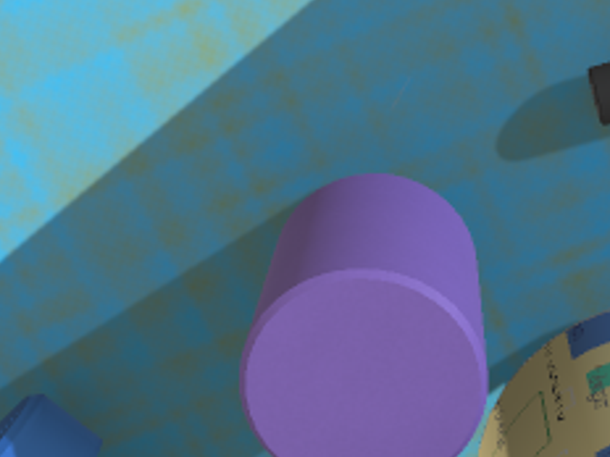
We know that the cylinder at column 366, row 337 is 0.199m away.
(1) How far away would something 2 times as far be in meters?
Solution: 0.398m
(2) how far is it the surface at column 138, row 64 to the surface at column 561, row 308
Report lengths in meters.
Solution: about 0.089m
